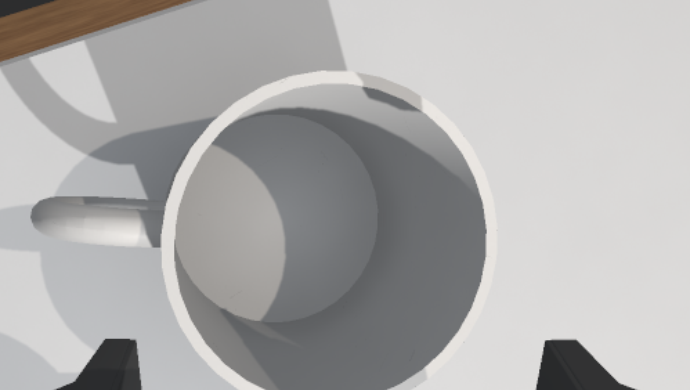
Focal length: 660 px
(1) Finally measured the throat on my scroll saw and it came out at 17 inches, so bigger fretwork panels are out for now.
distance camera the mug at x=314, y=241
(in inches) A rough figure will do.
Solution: 10
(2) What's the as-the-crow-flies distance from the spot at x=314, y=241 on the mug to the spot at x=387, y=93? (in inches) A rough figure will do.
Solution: 4
